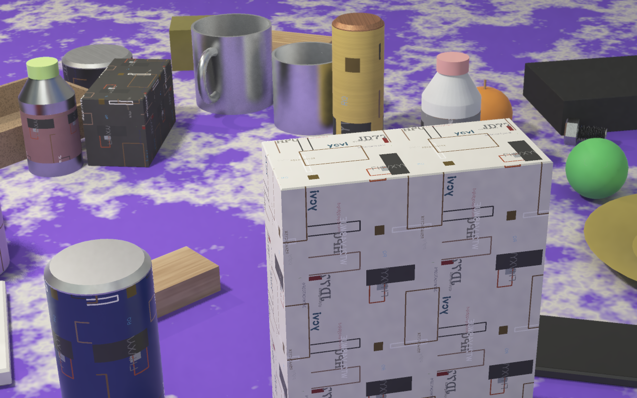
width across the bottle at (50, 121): 0.05 meters
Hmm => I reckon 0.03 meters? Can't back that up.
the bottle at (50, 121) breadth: 0.05 meters
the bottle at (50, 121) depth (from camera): 1.04 meters
